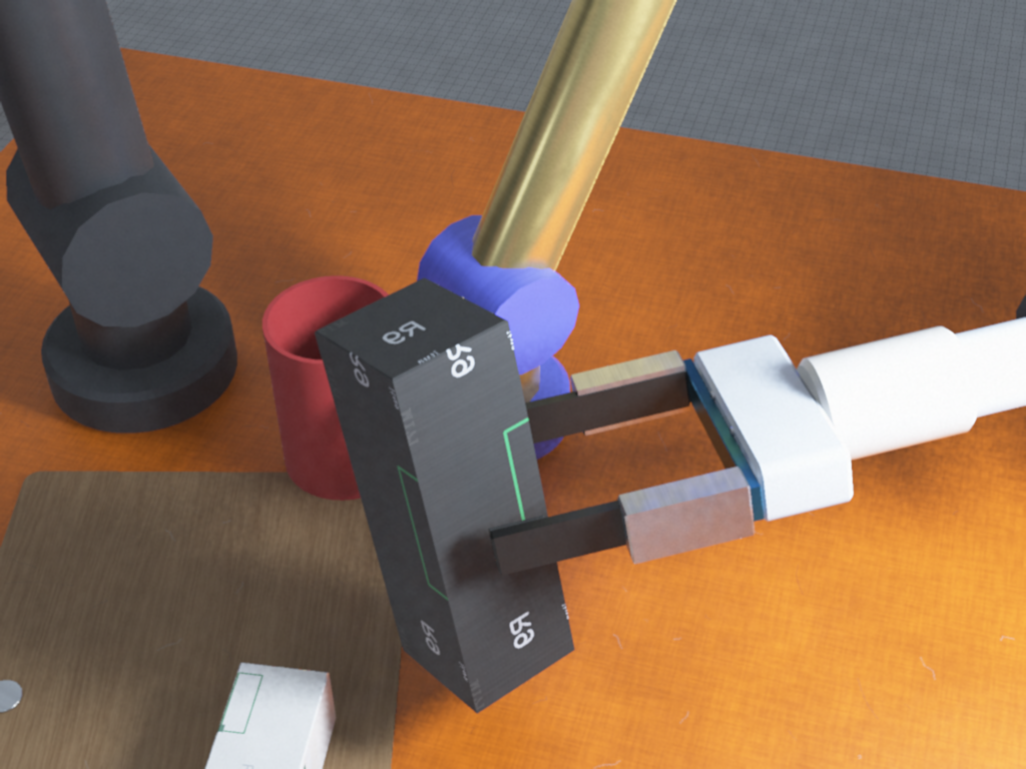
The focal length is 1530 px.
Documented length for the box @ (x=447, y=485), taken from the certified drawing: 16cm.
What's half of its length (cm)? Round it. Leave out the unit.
8
